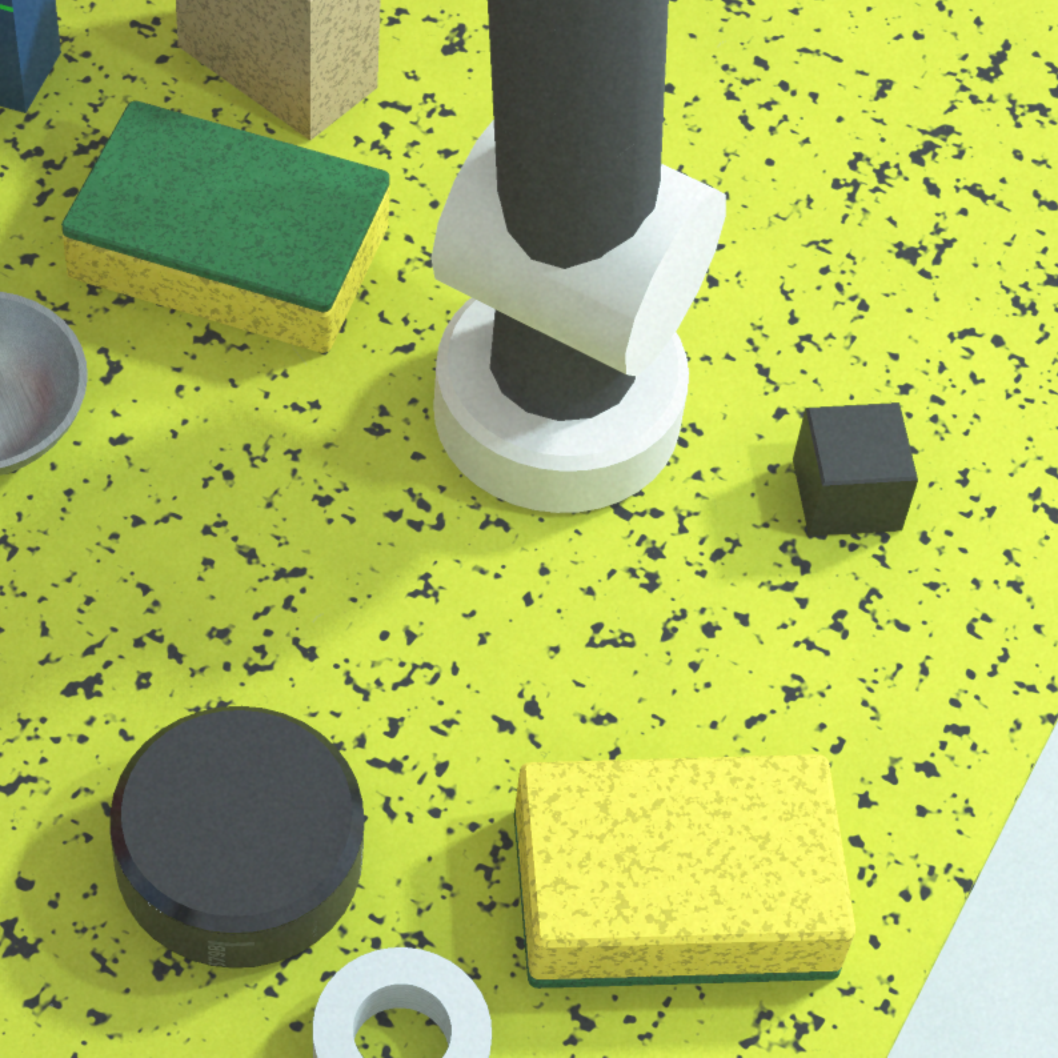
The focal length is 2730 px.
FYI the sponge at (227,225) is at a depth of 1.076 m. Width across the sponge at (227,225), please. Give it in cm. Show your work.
Depth = 107.6 cm (your figure)
Opposite edges: (198, 314), (251, 133)
Apparent span = √((251 − 198)² + (314 − 133)²) = 189 px
Real span = depth × apparent span ÷ focal length = 107.6 × 189 ÷ 2730 = 7.4 cm
